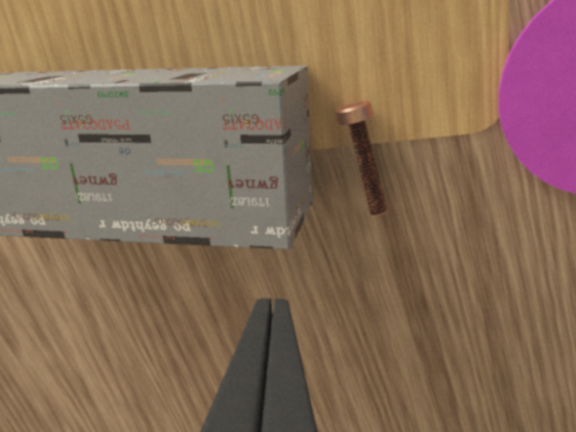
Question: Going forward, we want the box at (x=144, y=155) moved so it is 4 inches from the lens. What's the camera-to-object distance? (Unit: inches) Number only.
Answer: 7

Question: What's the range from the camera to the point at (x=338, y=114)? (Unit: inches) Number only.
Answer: 8

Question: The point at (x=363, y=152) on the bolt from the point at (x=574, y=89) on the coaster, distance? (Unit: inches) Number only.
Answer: 3

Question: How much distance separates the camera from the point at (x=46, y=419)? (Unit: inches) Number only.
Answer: 13

